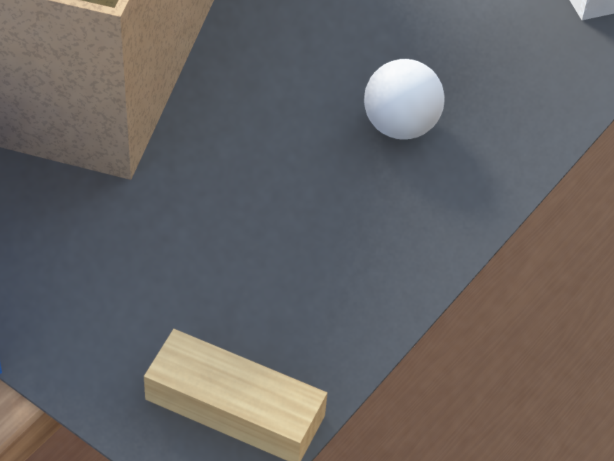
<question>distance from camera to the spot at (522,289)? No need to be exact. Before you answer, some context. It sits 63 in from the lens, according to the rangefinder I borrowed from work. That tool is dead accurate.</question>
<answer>Depth: 63 in.</answer>
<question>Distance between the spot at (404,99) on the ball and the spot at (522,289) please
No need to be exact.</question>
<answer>31 in</answer>
